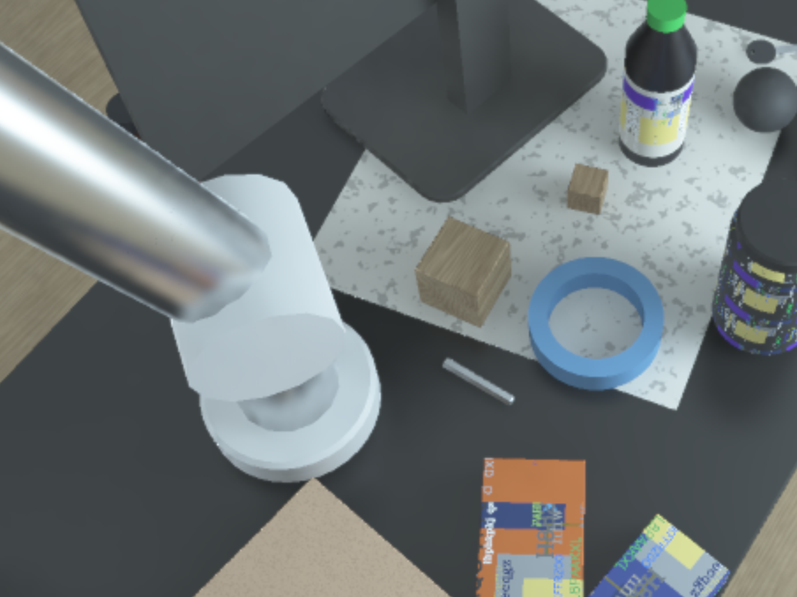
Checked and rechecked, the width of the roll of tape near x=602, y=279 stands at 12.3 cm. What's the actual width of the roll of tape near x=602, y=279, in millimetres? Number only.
123

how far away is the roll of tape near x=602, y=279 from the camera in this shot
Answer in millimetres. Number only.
1206

